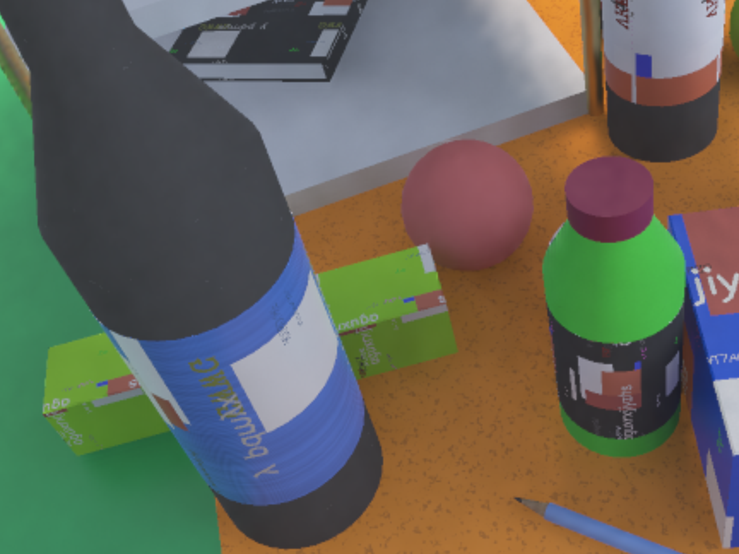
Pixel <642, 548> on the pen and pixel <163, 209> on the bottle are 0.23 m apart.
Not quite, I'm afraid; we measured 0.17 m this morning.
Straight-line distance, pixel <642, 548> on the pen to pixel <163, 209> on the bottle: 0.17 m.
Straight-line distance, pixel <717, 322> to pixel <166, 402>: 0.15 m.
